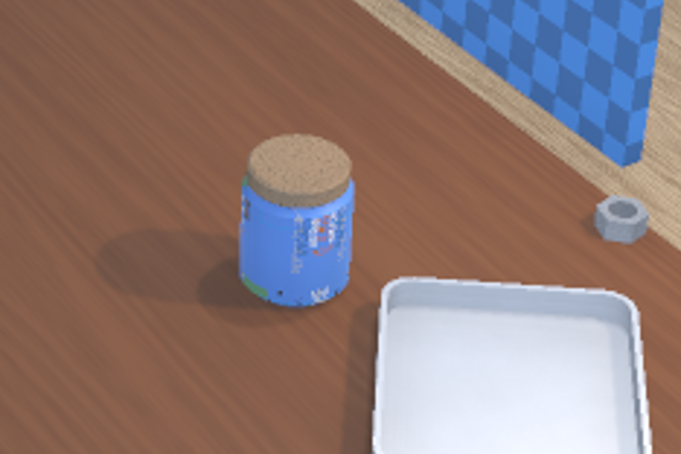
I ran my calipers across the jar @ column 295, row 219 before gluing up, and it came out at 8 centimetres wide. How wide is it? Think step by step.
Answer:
Physical span = 8.0 cm (given)
Answer: 8.0 cm
